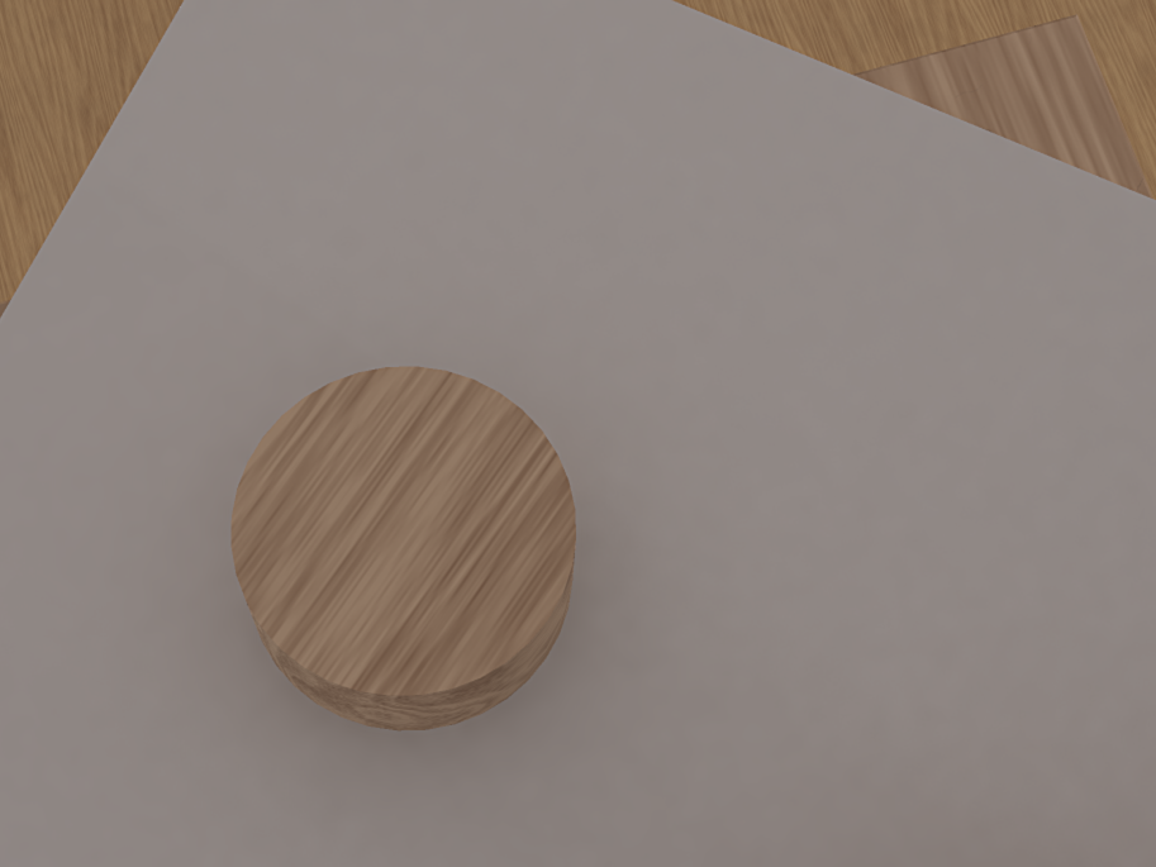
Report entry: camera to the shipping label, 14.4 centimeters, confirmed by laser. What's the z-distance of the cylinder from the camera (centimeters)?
33.1 centimeters

